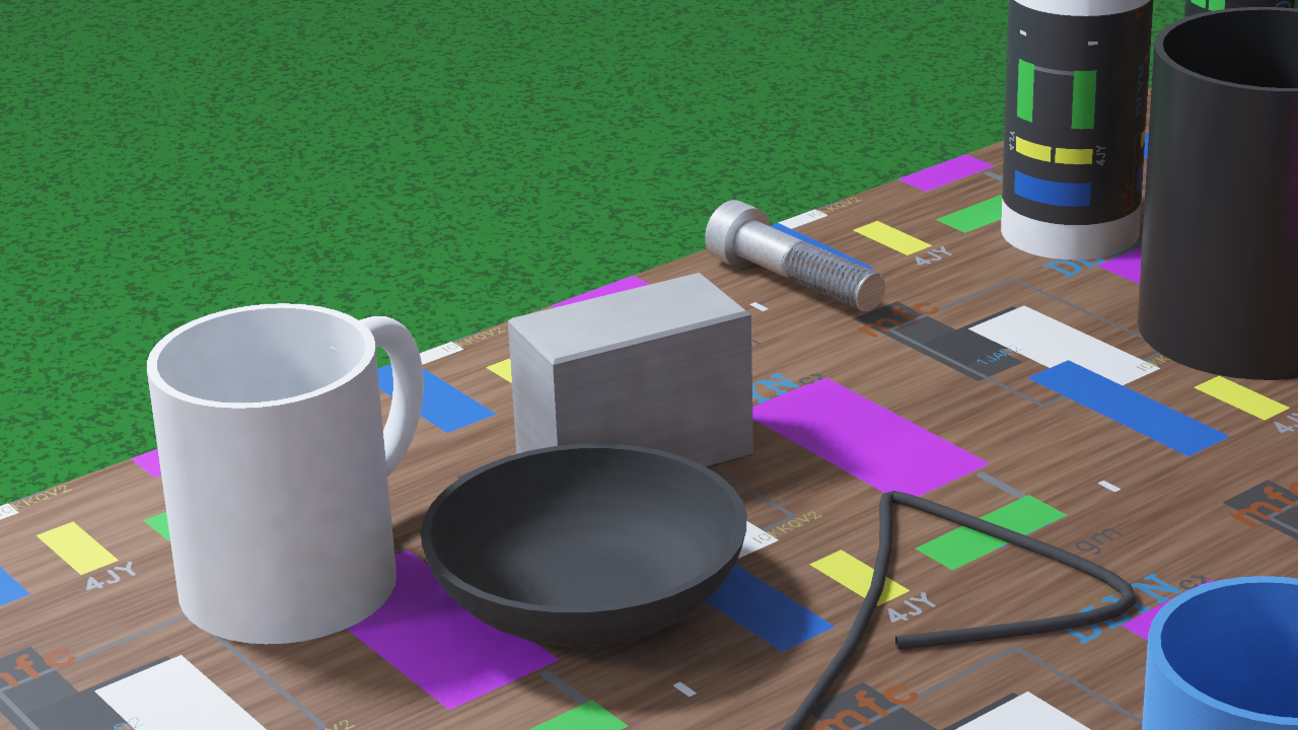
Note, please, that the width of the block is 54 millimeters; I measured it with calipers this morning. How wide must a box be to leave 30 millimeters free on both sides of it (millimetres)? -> 114 millimeters
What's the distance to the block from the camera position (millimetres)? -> approx. 859 millimeters
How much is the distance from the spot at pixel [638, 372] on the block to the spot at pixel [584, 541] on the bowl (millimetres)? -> approx. 61 millimeters
